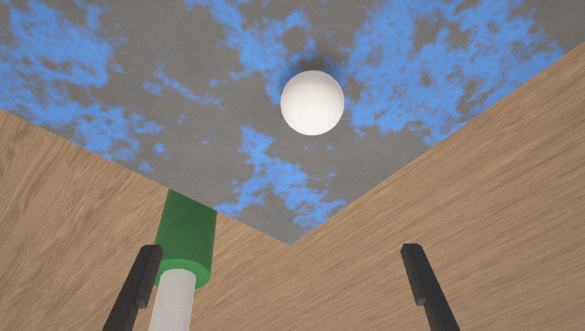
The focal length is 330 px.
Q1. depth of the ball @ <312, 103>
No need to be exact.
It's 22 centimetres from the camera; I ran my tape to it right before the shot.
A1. That's 22 centimetres.

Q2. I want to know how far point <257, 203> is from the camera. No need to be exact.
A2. It's 35 centimetres away.

